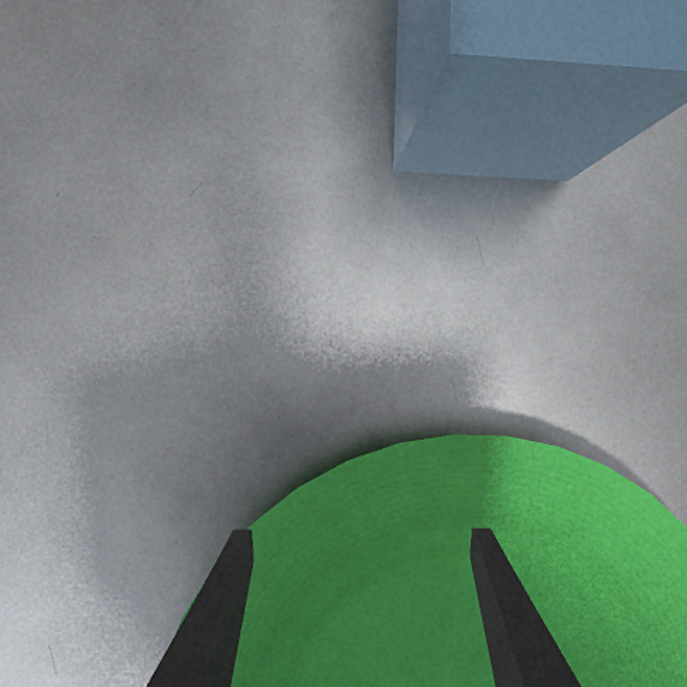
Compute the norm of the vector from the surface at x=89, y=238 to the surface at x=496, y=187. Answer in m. 0.11 m
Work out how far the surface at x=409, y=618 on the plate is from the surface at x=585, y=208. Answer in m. 0.121 m
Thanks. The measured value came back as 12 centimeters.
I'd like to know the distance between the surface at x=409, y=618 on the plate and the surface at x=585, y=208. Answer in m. 0.12 m
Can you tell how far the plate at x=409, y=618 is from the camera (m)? 0.165 m
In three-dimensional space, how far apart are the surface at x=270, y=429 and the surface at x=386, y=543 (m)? 0.042 m
